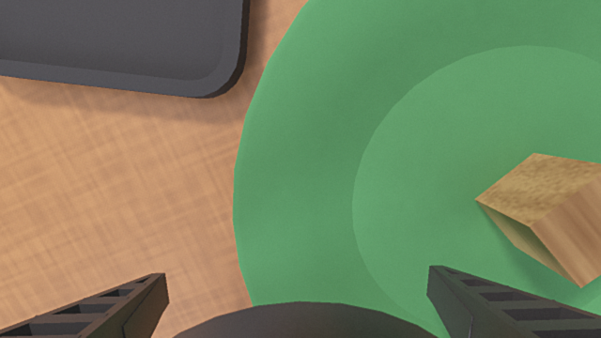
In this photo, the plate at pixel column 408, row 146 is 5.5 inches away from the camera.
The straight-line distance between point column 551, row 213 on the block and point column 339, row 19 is 4.6 inches.
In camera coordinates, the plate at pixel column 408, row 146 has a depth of 5.5 inches.
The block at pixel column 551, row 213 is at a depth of 4.2 inches.
